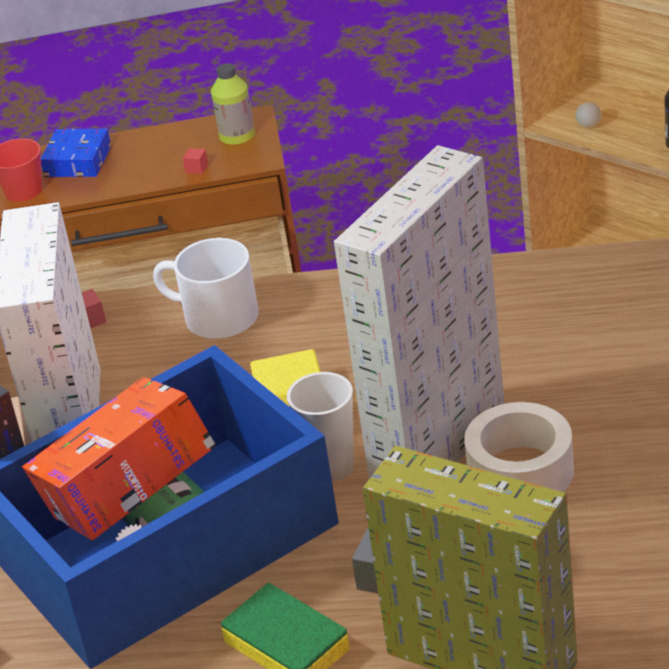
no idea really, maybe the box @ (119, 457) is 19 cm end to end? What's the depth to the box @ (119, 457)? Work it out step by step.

True size ≈ 17.6 cm
Endpoints: (49, 509), (190, 404)
Apparent size = √((190 − 49)² + (509 − 404)²) = 176 px
Focal length ≈ 1950 px
Distance = focal length × true size / apparent size = 1950 × 17.6 / 176 = 195.0 cm
